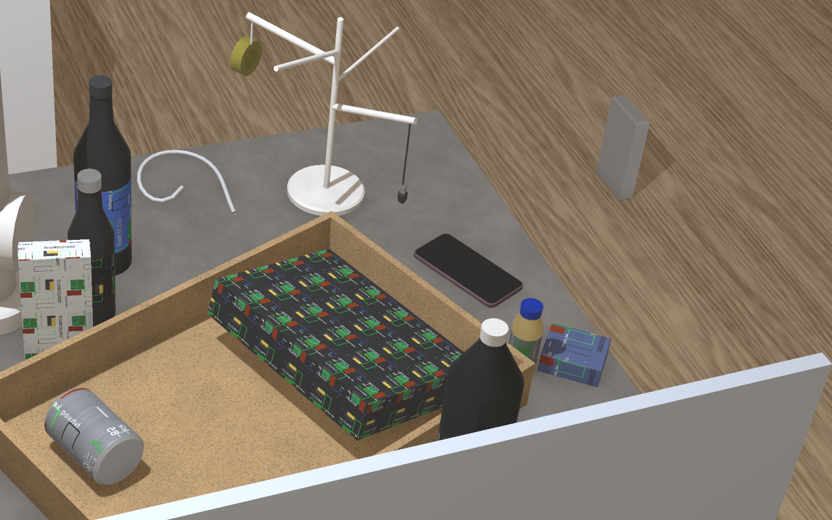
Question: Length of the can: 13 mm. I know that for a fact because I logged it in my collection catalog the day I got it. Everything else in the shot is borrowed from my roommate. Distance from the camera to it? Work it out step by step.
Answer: 13 mm can't be right, so I'll go by the picture.
Actual size ≈ 12.7 cm
Edge pixels: (56, 399), (131, 472)
Size in the image = sqrt((131 - 56)^2 + (472 - 399)^2) = 105 px
Focal length ≈ 1630 px
Depth = focal length * actual size / size in the image = 1630 * 12.7 / 105 = 197.2 cm
